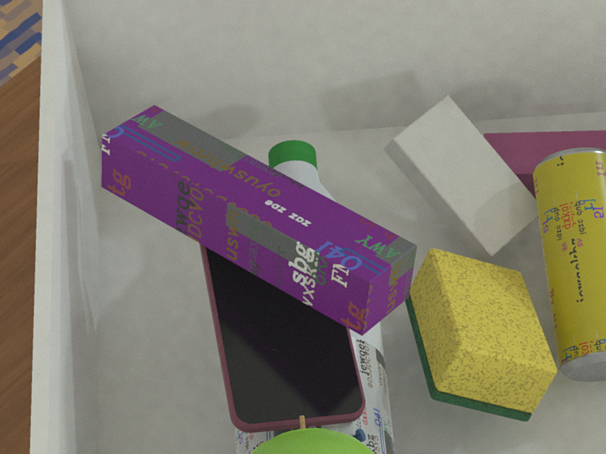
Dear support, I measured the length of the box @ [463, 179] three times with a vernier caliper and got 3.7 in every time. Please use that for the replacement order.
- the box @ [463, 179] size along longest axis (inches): 3.7
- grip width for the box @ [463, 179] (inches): 2.1
